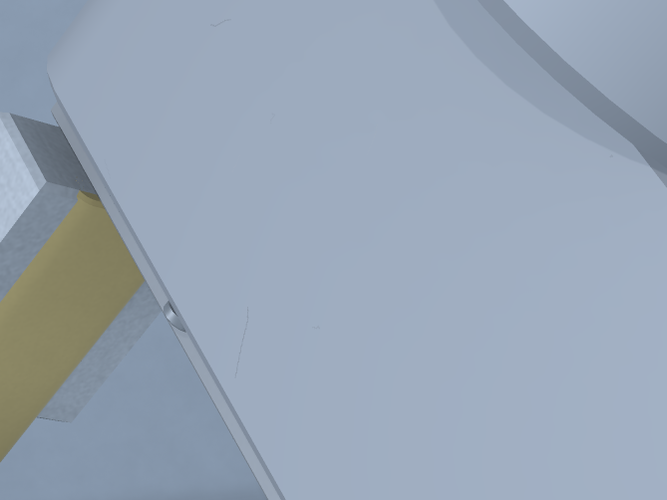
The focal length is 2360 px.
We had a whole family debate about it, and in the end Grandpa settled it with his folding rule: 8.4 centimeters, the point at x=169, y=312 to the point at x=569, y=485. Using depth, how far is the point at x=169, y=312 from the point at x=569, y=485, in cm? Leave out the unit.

8.4

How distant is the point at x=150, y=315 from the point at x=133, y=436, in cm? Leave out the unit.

386.4

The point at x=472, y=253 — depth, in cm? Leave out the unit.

31.8

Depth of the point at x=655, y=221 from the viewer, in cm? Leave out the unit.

29.8

